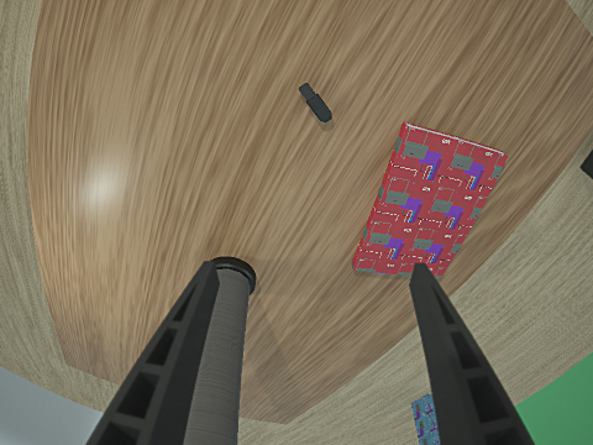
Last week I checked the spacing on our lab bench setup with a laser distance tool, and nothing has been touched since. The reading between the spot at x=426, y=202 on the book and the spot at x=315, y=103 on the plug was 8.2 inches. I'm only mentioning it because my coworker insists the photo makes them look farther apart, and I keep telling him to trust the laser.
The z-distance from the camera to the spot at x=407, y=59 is 12.9 inches.
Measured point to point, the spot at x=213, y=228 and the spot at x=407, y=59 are 13.8 inches apart.
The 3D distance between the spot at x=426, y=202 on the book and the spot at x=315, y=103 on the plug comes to 8.2 inches.
